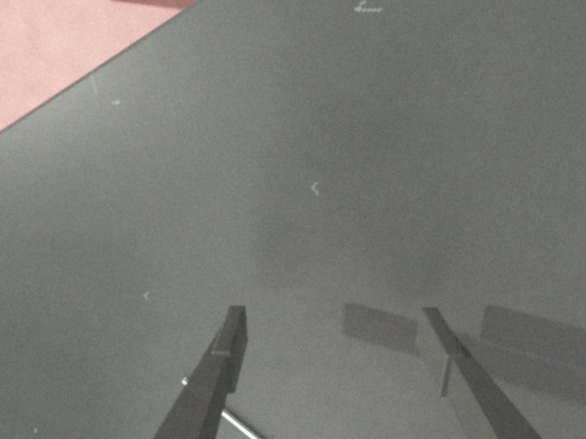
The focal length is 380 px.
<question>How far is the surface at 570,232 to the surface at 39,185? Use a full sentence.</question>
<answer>As the crow flies, the surface at 570,232 to the surface at 39,185 is 21 cm.</answer>
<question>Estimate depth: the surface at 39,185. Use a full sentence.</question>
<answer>The scene depth at the surface at 39,185 is 17 cm.</answer>
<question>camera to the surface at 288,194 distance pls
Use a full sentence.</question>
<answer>The camera is separated from the surface at 288,194 by 15 cm.</answer>
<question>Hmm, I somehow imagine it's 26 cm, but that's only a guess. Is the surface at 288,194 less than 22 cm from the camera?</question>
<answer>yes</answer>
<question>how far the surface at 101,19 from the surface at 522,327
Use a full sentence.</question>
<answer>In the real scene, the surface at 101,19 and the surface at 522,327 are separated by 100 cm, point to point.</answer>
